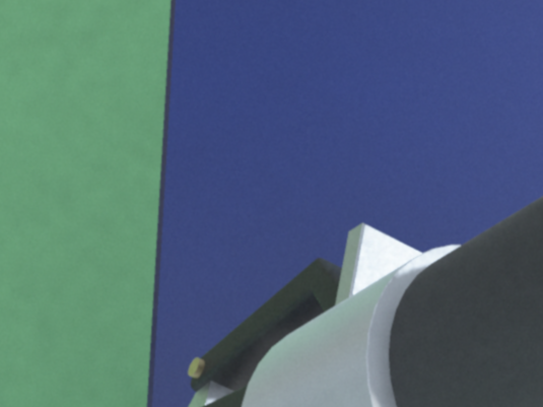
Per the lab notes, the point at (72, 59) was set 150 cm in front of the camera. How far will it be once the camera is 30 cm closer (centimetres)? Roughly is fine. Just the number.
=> 120
